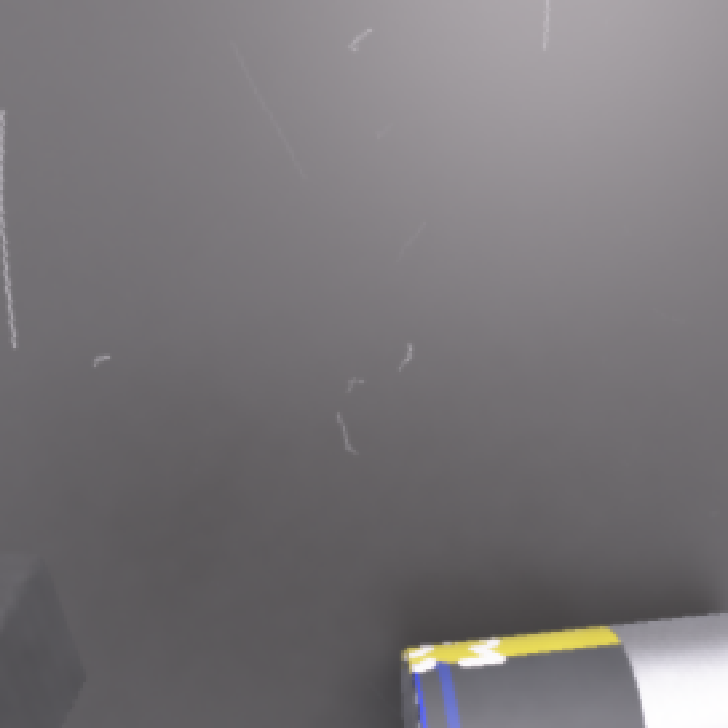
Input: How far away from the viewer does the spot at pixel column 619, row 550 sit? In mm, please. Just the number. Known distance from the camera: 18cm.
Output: 180
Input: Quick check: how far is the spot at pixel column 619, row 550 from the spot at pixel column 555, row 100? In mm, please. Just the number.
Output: 80
